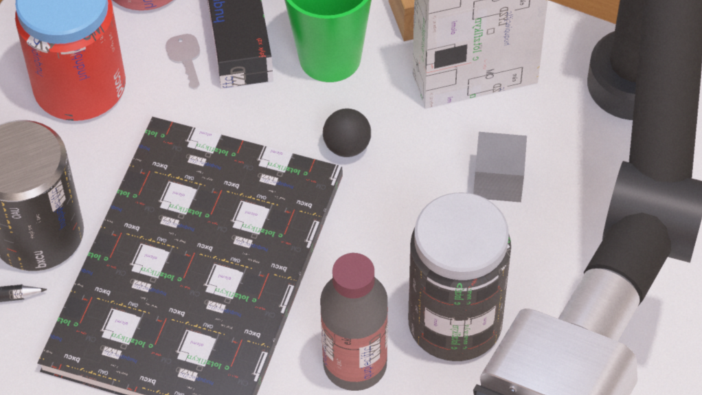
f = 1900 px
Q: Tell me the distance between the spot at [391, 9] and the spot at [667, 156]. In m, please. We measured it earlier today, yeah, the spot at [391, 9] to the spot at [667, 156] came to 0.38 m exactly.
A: 0.38 m
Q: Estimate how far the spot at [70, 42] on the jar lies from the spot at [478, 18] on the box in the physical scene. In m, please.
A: 0.3 m
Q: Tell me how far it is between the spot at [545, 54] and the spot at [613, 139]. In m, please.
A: 0.1 m
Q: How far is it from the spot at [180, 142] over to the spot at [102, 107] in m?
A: 0.07 m
